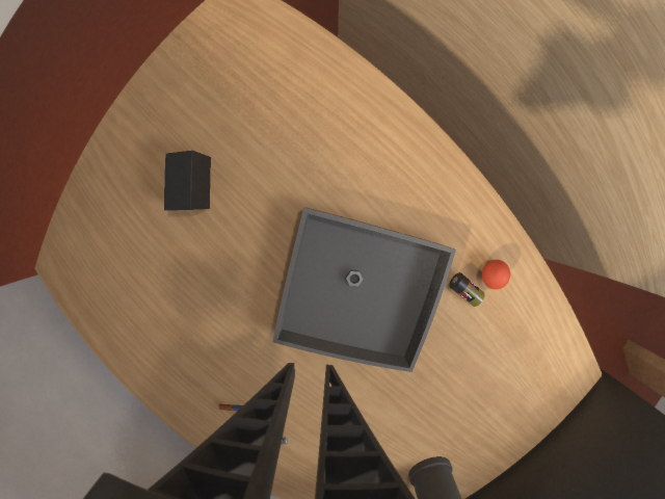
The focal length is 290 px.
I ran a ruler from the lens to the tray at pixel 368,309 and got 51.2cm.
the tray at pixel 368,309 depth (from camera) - 51.2cm.
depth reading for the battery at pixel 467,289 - 47.5cm.
